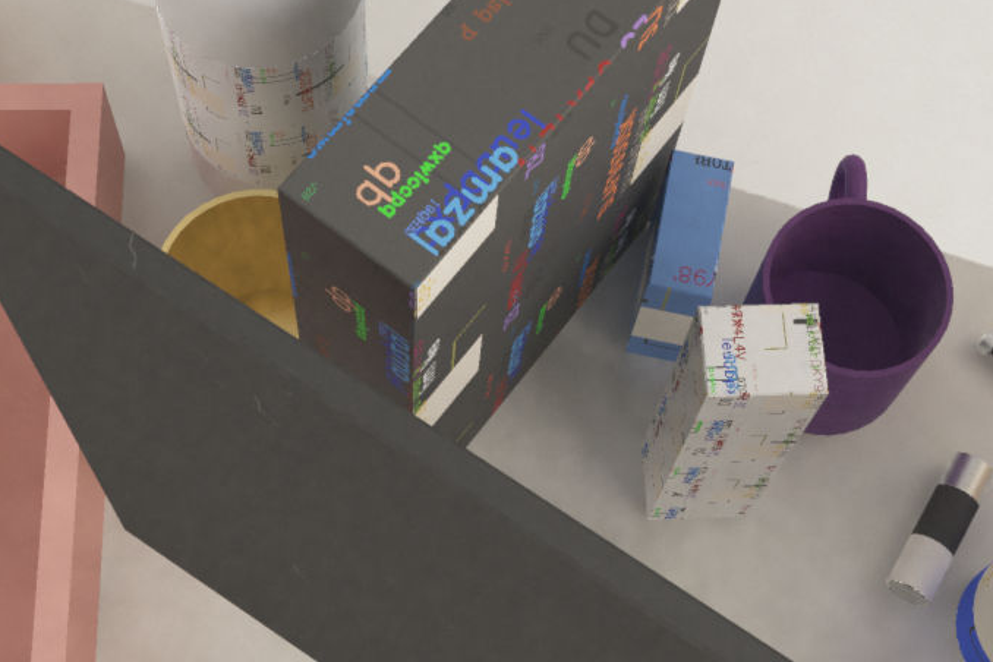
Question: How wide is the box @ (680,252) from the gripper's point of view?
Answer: The width of the box @ (680,252) is 0.031 meters.

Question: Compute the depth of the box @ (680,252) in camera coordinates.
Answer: The range from the camera to the box @ (680,252) is 0.813 meters.

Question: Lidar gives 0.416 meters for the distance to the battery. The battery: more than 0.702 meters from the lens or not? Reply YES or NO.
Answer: NO

